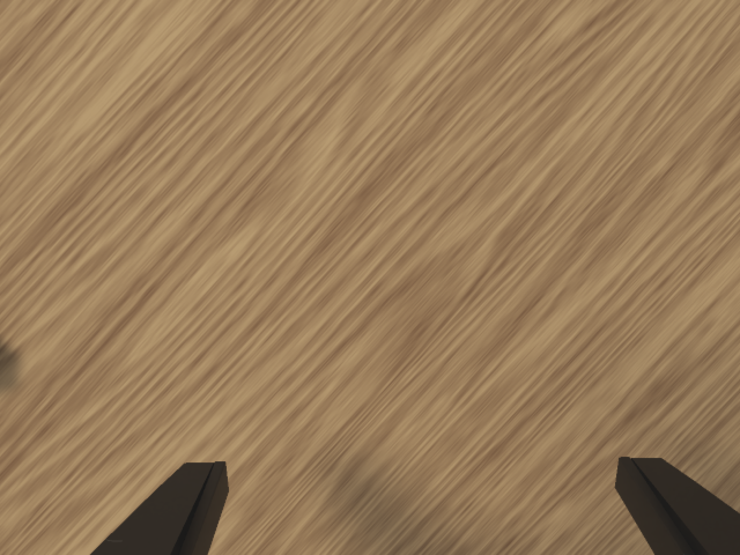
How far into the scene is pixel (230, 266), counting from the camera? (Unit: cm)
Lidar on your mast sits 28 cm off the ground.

Around 16.6 cm.

